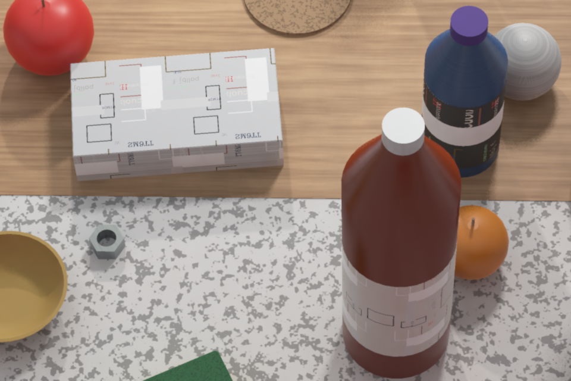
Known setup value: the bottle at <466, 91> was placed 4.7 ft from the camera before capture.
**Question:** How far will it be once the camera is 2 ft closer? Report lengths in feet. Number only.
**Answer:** 2.7

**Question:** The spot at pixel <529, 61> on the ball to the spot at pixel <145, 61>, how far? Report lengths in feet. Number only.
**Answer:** 0.9

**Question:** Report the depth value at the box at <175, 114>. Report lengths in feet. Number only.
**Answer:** 5

